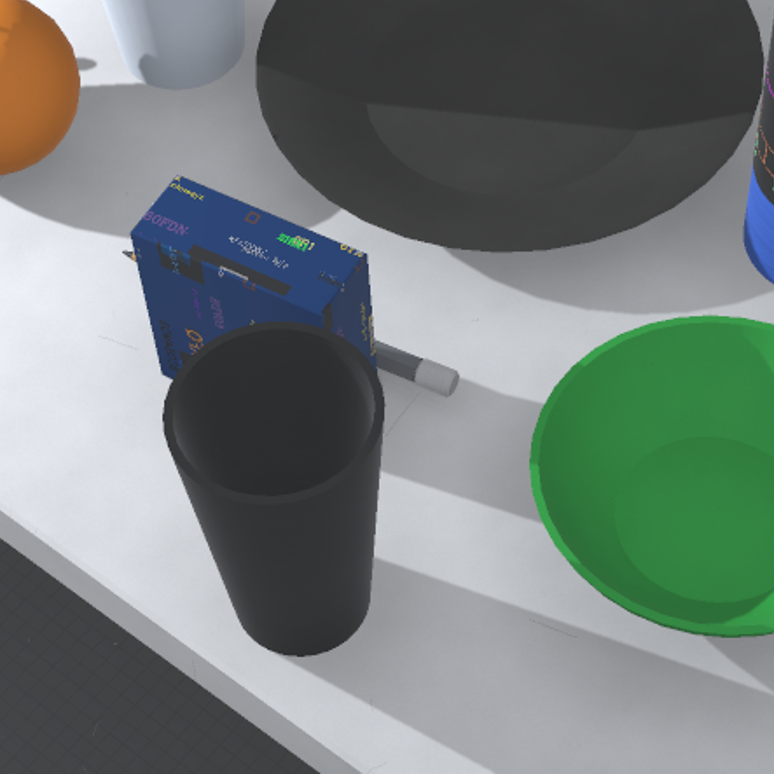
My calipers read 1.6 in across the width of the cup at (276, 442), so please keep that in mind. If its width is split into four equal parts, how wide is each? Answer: 0.4 in
